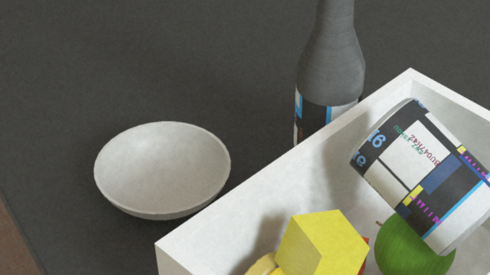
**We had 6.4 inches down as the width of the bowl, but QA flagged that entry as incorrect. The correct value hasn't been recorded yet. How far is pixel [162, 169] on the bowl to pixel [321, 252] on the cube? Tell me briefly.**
approx 10.6 inches

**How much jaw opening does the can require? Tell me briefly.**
2.8 inches wide.

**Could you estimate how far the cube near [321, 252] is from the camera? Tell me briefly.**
About 23.7 inches.

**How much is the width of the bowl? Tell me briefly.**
About 4.9 inches.

